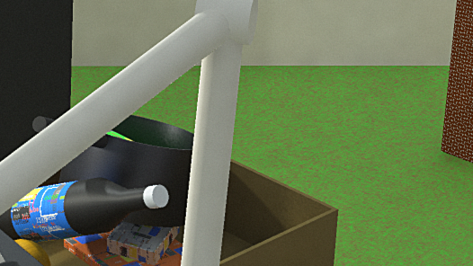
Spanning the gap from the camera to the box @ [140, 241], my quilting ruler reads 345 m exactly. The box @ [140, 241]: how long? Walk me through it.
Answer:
345 m can't be right, so I'll go by the picture.
Distance ≈ 345.2 cm
Edge pixels: (107, 240), (168, 245)
Span in the image = √((168 - 107)² + (245 - 240)²) = 61 px
Focal length ≈ 2420 px
Real span = distance · span in the image / focal length = 345.2 · 61 / 2420 = 8.7 cm
